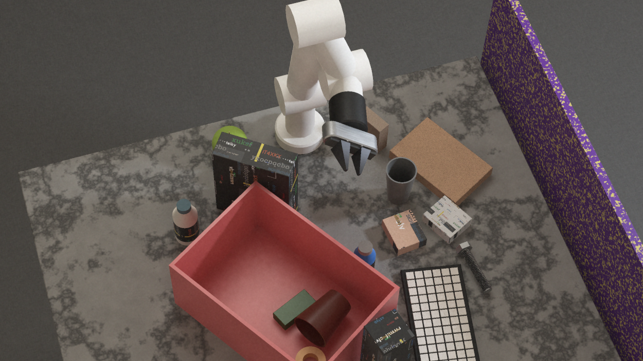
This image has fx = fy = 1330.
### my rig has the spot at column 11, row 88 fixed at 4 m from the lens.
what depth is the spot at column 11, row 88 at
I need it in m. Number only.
4

